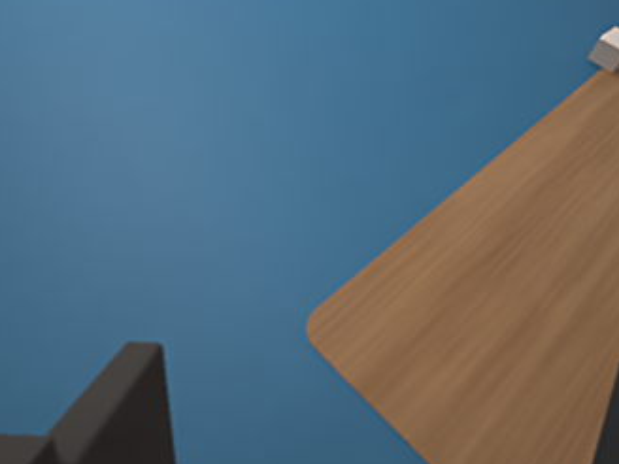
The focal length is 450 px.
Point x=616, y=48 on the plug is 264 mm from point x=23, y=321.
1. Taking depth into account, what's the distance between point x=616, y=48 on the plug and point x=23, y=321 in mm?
264 mm.
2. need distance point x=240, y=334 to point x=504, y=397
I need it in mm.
75 mm.
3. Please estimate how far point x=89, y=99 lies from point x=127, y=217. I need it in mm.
61 mm.
